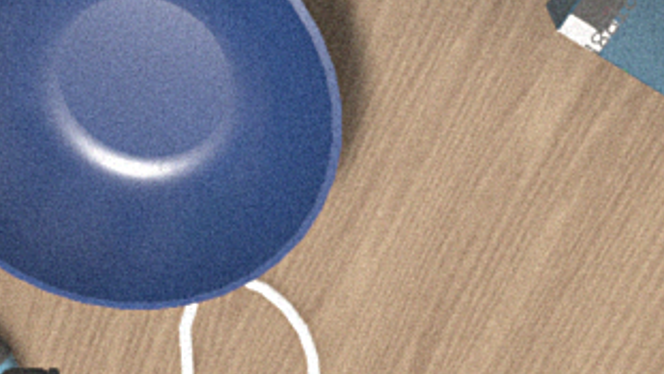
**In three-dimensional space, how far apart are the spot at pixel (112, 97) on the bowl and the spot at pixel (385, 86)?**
9.9cm

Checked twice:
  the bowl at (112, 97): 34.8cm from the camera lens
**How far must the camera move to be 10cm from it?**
24.8cm

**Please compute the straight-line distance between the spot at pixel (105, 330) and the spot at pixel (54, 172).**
7.7cm

